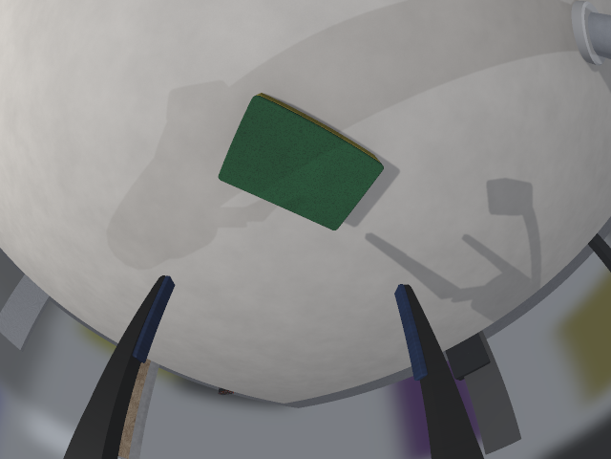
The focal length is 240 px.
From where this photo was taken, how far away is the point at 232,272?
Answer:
about 0.276m
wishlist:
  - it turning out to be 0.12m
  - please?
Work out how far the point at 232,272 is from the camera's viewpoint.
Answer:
about 0.276m
